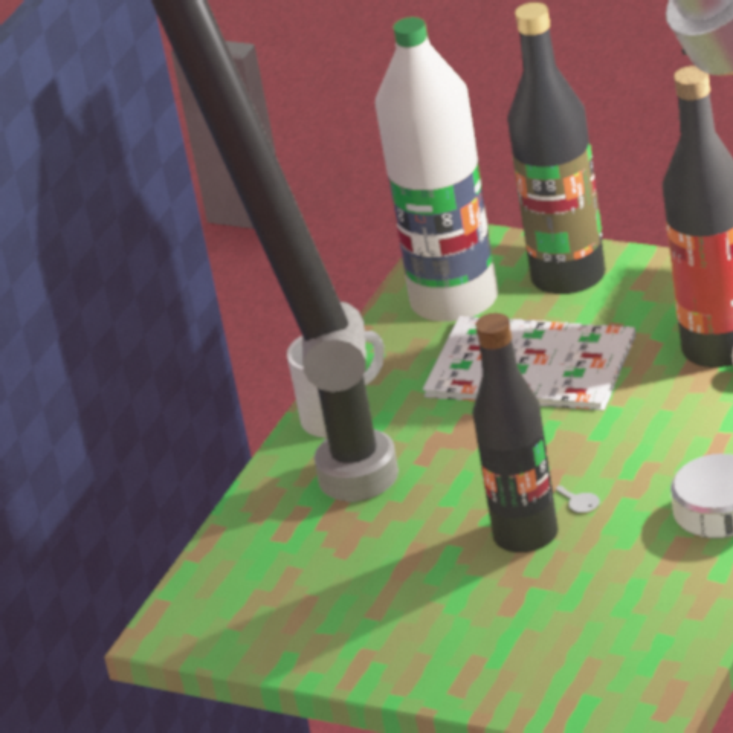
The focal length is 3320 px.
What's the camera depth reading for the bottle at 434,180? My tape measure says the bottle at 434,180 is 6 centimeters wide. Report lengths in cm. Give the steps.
Physical span = 6.0 cm (from the question)
Edge pixels: (388, 175), (477, 161)
Apparent span = sqrt((477 - 388)**2 + (175 - 161)**2) = 90 px
Distance from the camera = focal length * physical span / apparent span = 3320 * 6.0 / 90 = 221.3 cm
